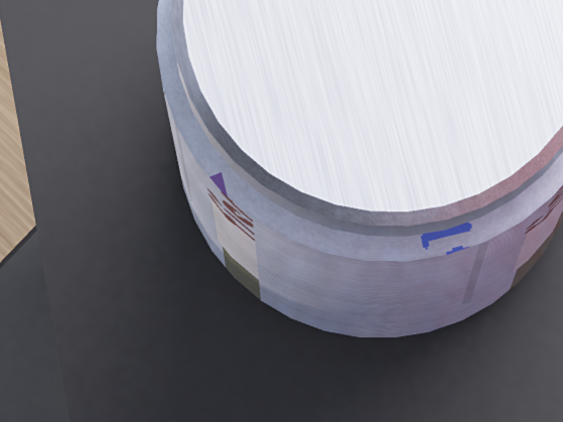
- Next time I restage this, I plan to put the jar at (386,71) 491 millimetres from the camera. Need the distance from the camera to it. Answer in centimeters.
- ~60.3 cm
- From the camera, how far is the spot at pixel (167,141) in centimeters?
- ~73.1 cm
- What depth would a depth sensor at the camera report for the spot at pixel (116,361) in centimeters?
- ~72.4 cm
